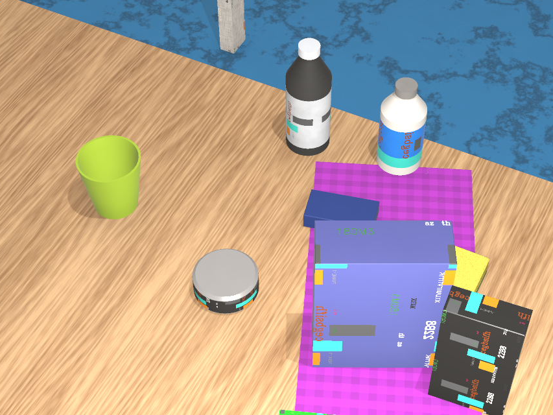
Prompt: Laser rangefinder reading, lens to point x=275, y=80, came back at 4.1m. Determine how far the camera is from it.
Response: 4.1m, as you mentioned.

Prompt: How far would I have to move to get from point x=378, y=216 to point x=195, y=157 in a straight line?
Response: Straight line: 0.4m.

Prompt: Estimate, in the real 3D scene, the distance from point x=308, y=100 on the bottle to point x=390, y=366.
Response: 0.5m

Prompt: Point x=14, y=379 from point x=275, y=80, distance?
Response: Straight line: 2.4m.

